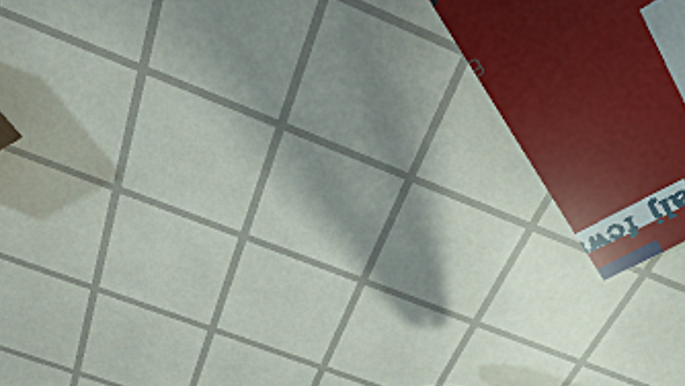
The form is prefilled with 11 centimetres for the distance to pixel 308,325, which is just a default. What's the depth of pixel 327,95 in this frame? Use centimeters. about 15 centimetres
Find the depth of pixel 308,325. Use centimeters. about 18 centimetres
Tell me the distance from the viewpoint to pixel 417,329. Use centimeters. about 17 centimetres
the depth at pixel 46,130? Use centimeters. about 16 centimetres
